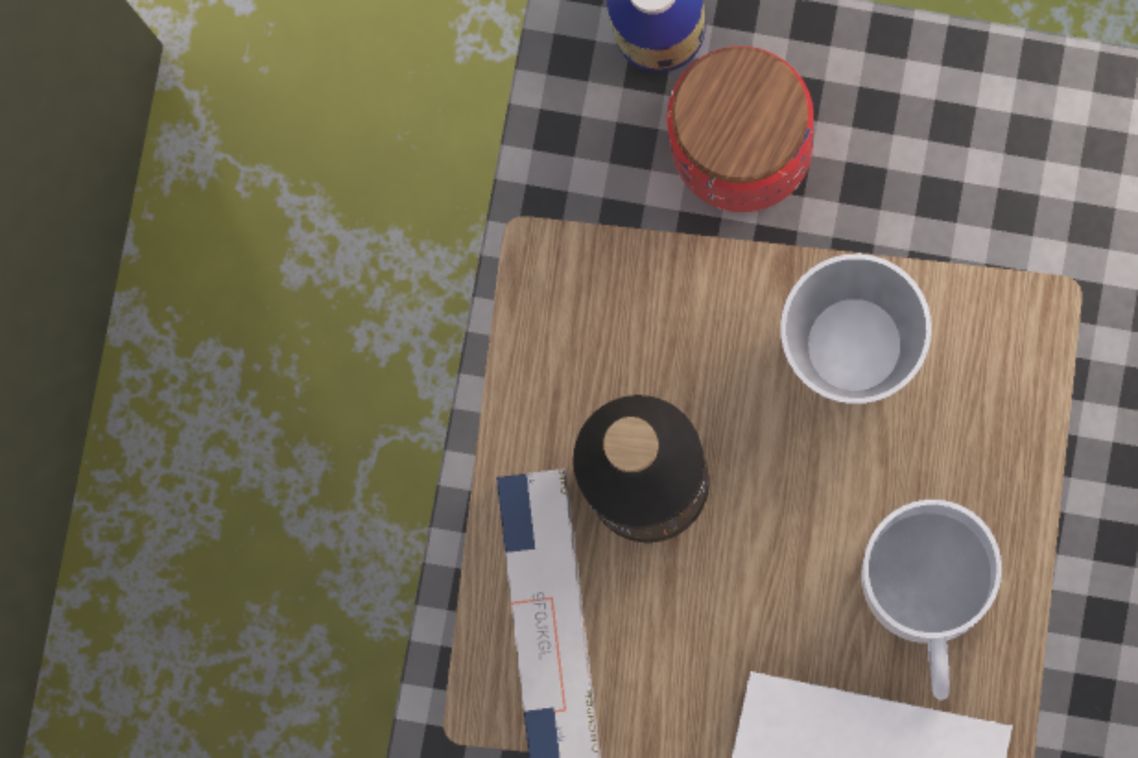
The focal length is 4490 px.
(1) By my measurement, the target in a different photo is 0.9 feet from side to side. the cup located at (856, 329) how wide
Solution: 0.3 feet.
